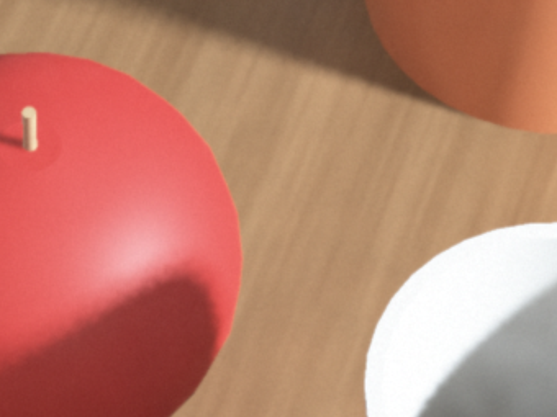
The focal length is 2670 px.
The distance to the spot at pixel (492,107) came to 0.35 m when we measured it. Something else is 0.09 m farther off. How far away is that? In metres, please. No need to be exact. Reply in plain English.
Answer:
That comes to 0.44 m.
